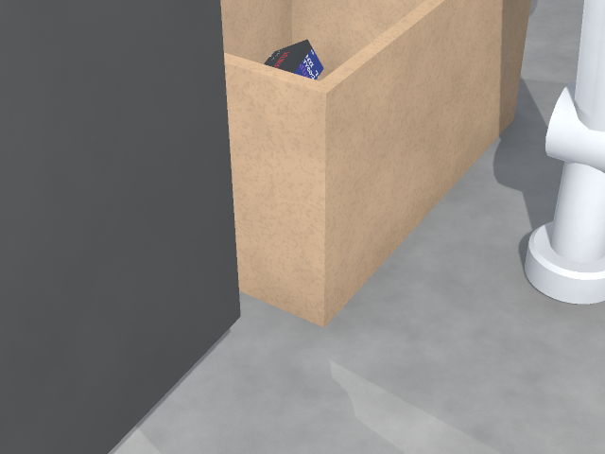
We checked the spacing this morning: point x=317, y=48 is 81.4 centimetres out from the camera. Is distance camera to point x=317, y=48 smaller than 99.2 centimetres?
Yes
